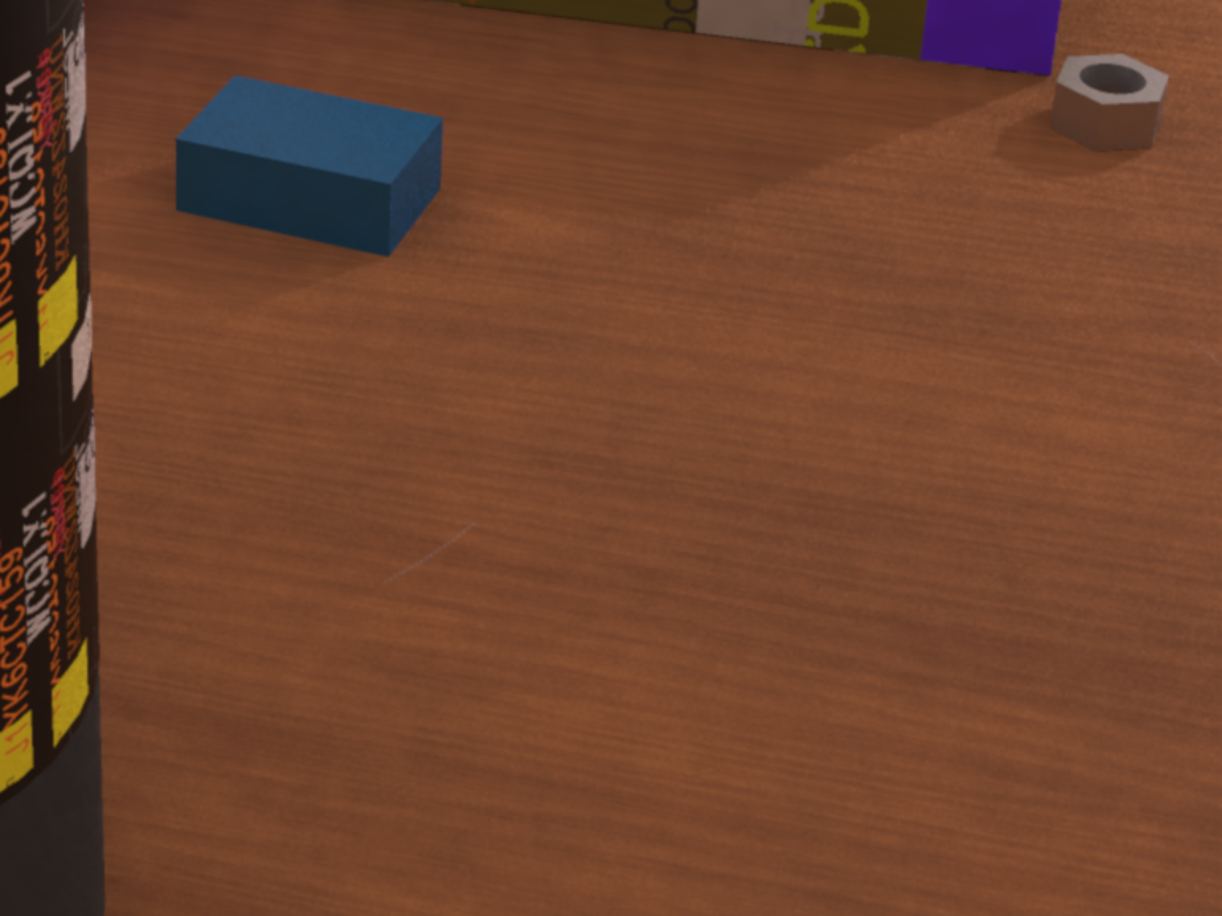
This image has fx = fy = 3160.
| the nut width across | 2 centimetres |
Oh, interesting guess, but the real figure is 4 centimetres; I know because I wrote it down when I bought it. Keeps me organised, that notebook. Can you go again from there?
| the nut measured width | 4 centimetres |
